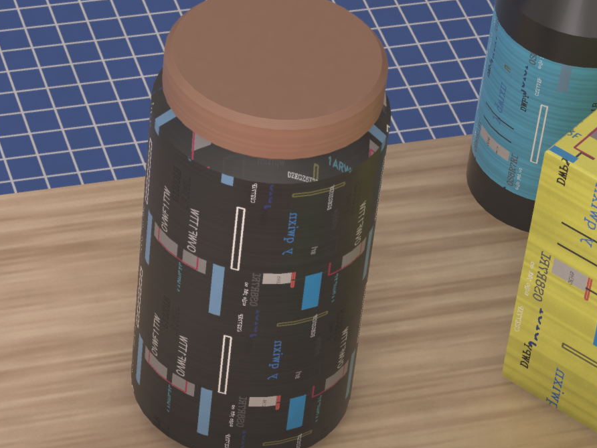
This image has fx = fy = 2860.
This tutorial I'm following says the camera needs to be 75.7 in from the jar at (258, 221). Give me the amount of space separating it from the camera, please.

33.1 in

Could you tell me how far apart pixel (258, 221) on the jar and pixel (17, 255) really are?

6.4 in

